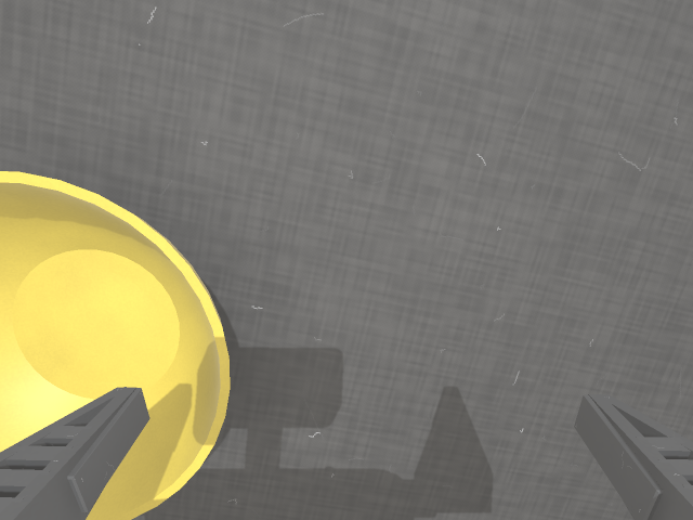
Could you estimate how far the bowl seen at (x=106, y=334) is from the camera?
That's 148 millimeters.

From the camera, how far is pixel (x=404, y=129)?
Estimated at 143 millimeters.

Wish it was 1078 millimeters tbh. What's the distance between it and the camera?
It's 143 millimeters away.

